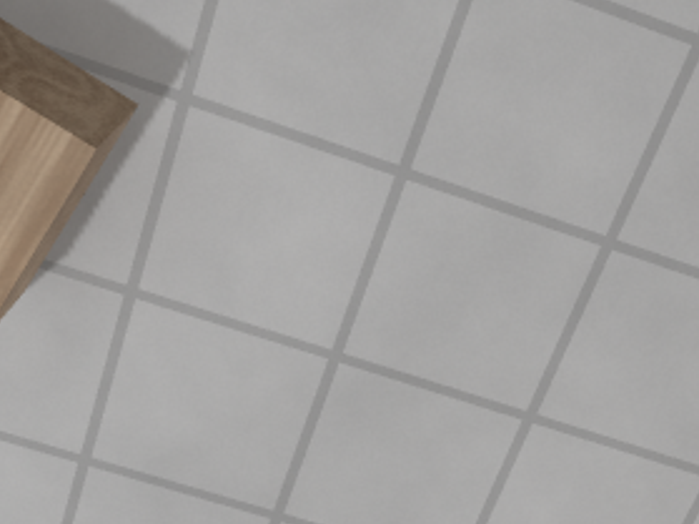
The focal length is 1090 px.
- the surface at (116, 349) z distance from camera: 26.2 cm
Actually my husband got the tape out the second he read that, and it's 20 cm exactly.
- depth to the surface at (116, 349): 20 cm
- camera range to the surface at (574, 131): 17.4 cm
